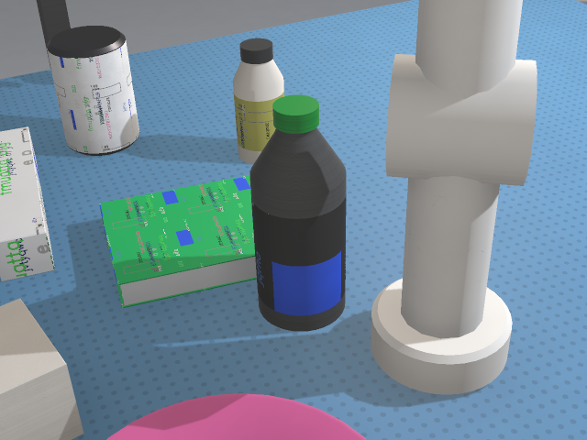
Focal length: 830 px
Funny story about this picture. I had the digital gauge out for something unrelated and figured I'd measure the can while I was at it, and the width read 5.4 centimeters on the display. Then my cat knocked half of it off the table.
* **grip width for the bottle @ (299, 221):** 4.7 centimeters
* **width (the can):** 5.4 centimeters
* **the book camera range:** 48.9 centimeters
